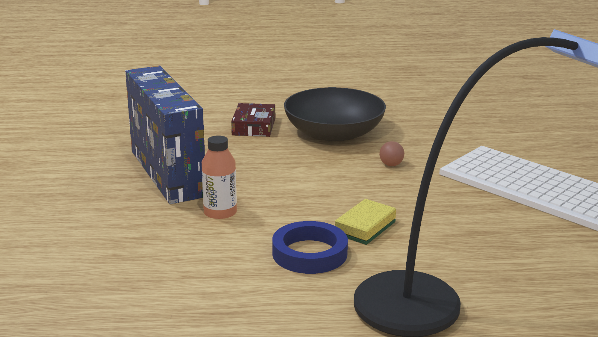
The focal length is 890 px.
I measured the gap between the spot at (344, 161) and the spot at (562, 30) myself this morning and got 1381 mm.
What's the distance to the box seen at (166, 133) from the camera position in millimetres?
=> Around 1882 mm.
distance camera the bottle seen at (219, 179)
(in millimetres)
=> Around 1857 mm.
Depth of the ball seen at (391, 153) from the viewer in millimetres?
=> Around 2100 mm.
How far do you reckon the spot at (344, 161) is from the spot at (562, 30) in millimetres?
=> 1381 mm.
